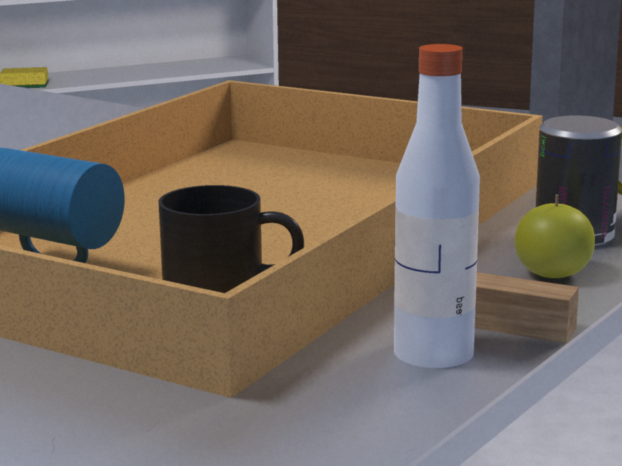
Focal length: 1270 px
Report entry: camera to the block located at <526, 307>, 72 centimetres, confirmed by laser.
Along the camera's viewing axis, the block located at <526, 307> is 72 centimetres out.
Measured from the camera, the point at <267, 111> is 111.7 centimetres away.
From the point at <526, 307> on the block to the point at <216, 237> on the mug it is 18.4 centimetres.
